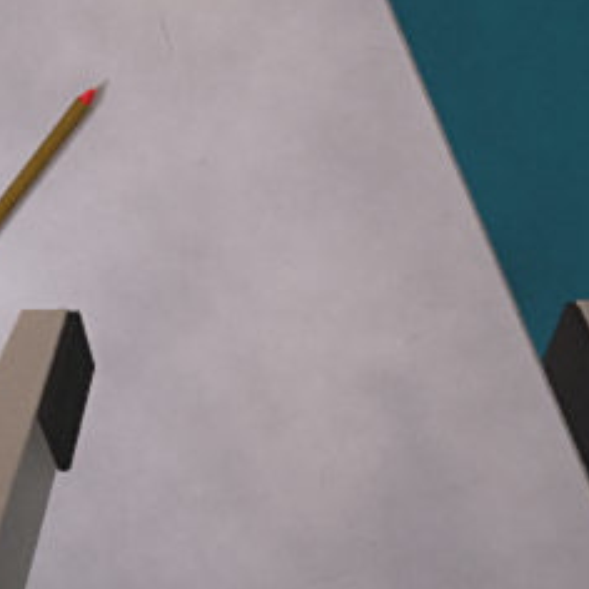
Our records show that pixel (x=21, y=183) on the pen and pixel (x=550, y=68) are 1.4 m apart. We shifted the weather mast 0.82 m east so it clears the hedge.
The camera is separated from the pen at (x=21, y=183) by 0.38 m.
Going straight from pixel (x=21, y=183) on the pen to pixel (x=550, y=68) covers 1.4 m.
